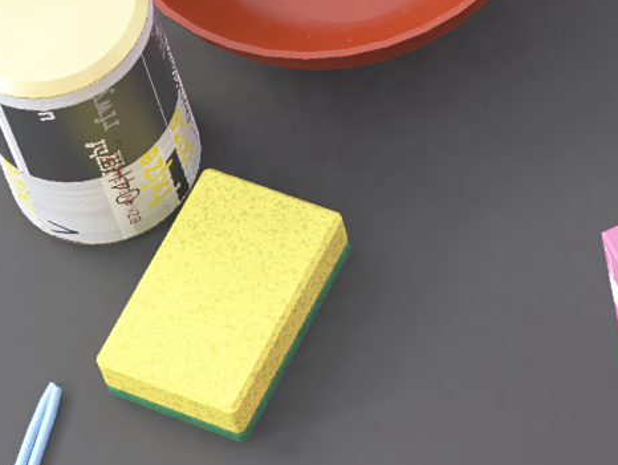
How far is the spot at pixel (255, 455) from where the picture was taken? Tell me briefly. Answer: 1.42 m, roughly.
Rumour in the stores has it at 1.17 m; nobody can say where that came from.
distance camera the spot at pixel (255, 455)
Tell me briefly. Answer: Roughly 1.42 m from the viewpoint.
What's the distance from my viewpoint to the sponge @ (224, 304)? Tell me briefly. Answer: Estimated at 1.42 m.
